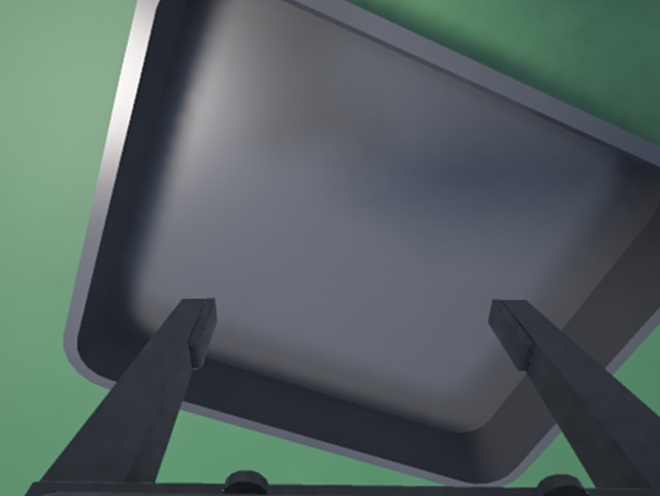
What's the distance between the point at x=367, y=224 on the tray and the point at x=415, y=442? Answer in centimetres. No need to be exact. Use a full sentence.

The Euclidean distance from the point at x=367, y=224 on the tray to the point at x=415, y=442 measures 12 centimetres.

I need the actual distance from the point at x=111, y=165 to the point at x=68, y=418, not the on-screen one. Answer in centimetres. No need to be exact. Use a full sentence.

As the crow flies, the point at x=111, y=165 to the point at x=68, y=418 is 17 centimetres.

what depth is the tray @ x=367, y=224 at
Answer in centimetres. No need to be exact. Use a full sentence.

The range from the camera to the tray @ x=367, y=224 is 18 centimetres.

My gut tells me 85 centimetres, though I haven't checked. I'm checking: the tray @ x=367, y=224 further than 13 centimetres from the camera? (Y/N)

Y

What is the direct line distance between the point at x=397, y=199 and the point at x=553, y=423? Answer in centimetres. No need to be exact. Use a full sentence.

The segment joining the point at x=397, y=199 and the point at x=553, y=423 has a length of 13 centimetres.

